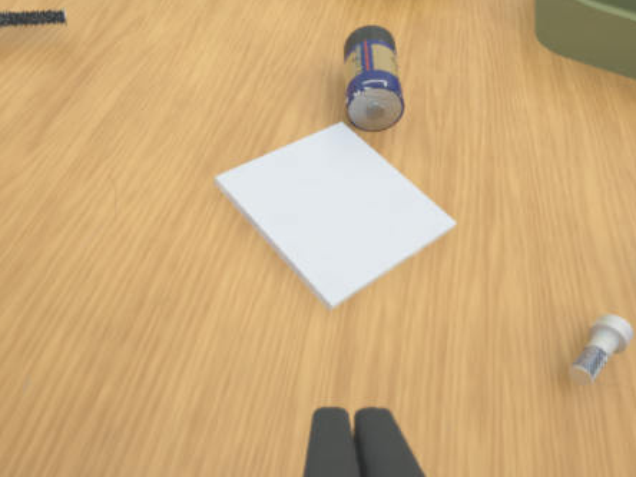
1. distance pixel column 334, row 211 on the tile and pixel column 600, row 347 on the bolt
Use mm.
104
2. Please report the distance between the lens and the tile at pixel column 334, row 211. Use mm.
213
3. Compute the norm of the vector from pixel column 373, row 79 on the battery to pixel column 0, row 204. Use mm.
156
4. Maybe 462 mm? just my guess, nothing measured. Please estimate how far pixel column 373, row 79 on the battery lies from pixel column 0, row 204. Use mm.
156
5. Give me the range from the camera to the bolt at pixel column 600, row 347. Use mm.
192
